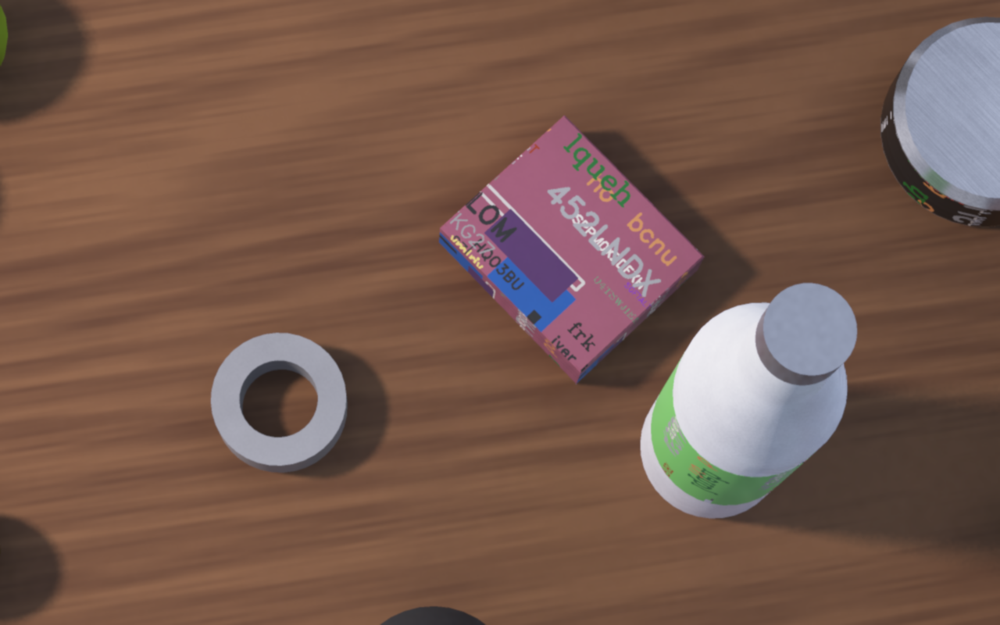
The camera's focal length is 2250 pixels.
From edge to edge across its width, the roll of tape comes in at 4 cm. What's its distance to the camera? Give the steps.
Real size: about 4.0 cm (your figure)
Edge pixels: (219, 432), (339, 372)
Size in the image = sqrt((339 - 219)^2 + (432 - 372)^2) = 134 px
Distance from the camera = focal length * real size / size in the image = 2250 * 4.0 / 134 = 67.2 cm
